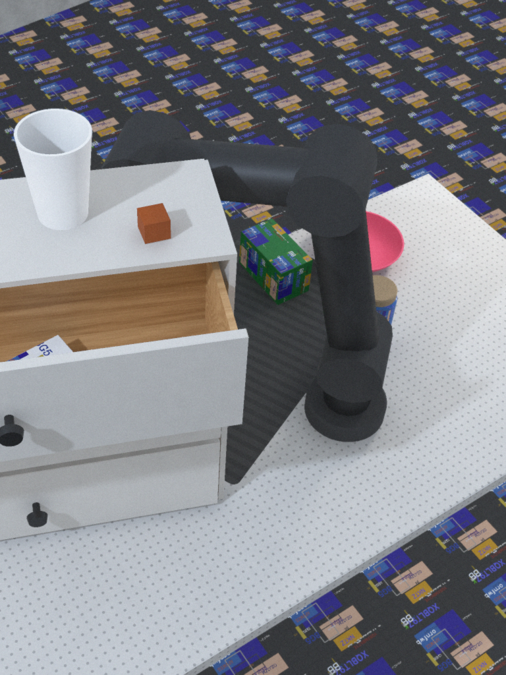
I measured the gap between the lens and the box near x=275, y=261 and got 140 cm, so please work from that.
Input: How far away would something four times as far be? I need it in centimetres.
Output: 560 cm.
